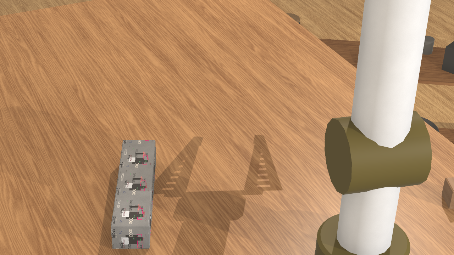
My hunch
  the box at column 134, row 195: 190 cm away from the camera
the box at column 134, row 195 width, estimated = 5 cm.
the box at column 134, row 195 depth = 104 cm.
